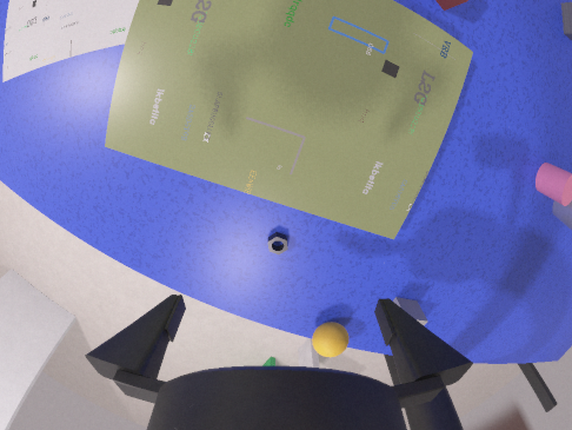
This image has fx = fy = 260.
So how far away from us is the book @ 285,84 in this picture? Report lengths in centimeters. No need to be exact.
approximately 15 centimetres
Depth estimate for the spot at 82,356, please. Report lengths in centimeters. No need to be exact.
approximately 168 centimetres
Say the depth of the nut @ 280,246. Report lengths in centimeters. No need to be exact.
approximately 23 centimetres
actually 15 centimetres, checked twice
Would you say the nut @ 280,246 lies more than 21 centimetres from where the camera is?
no
